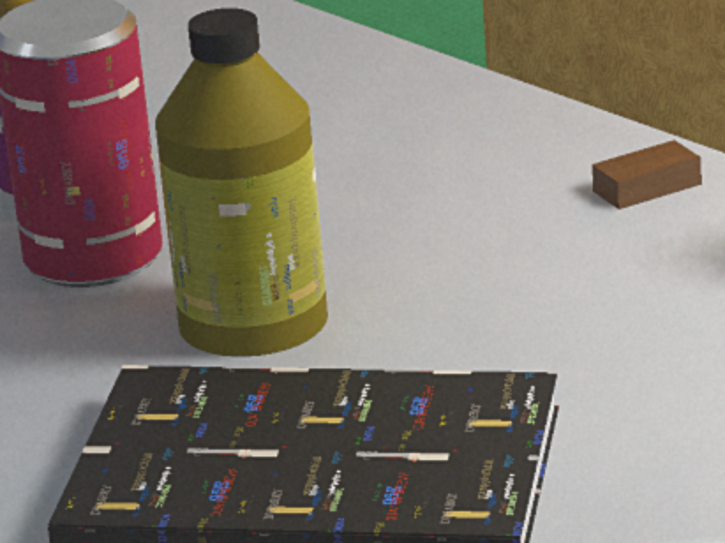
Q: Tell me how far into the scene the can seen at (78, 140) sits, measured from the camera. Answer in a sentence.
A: Its depth is about 1.4 m.
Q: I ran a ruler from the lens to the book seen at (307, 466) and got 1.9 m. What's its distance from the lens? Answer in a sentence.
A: You said it's 1.9 m.
